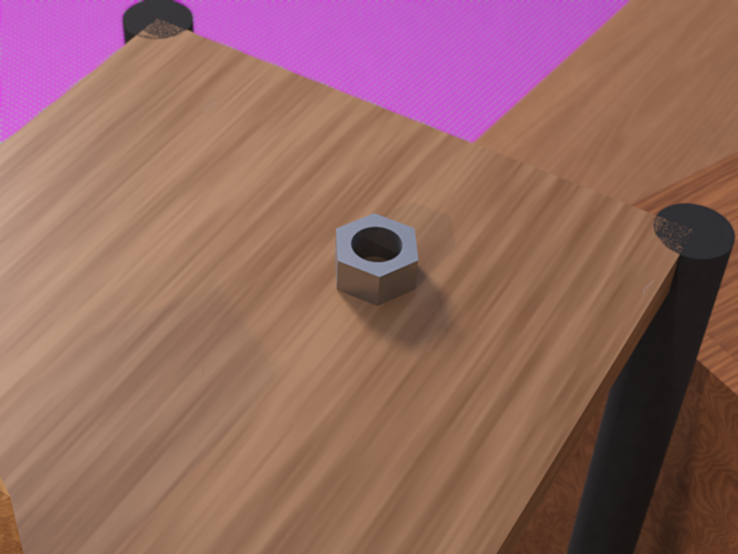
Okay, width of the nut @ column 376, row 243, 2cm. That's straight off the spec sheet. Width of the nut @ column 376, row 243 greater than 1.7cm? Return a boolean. True
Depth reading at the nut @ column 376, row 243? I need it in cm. 34.6
